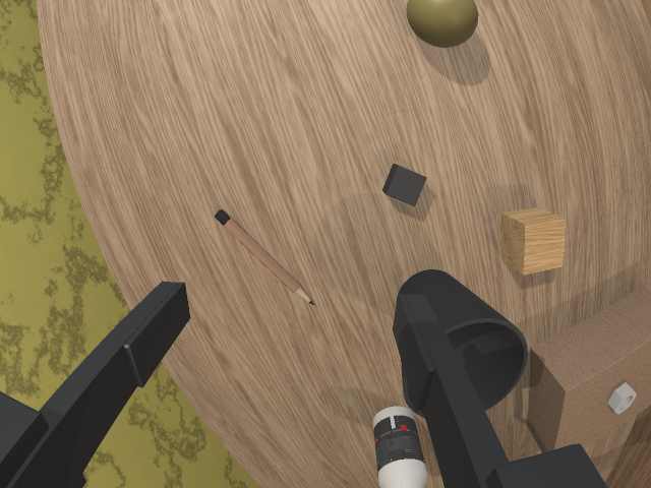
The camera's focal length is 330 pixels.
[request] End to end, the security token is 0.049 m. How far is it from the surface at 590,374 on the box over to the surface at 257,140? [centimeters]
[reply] 39.3cm
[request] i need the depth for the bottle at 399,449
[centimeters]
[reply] 27.9cm
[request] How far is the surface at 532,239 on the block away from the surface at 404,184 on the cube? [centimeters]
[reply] 11.8cm
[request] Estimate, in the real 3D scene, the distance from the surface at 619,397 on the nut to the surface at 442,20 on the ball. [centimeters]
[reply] 41cm
